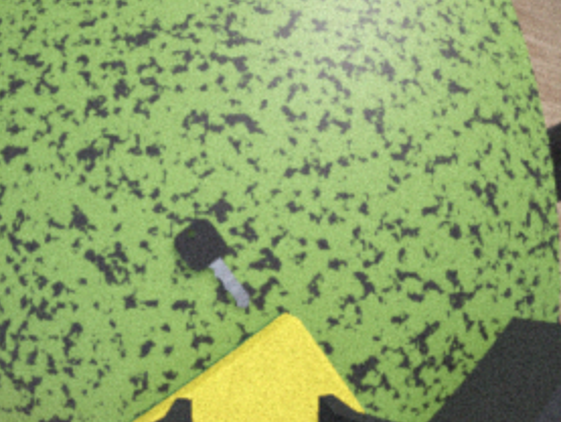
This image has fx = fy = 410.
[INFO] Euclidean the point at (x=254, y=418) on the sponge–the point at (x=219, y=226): 9.8 centimetres
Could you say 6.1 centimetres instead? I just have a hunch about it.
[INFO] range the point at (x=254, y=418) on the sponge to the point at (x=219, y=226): 9.8 centimetres
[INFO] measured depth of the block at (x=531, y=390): 16.8 centimetres
